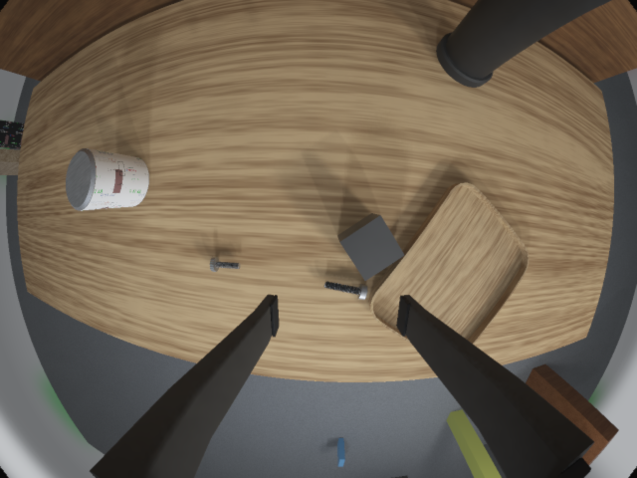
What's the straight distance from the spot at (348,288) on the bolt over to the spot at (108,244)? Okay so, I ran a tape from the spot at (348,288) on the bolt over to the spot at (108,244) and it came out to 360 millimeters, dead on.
360 millimeters
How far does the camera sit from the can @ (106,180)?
182 millimeters
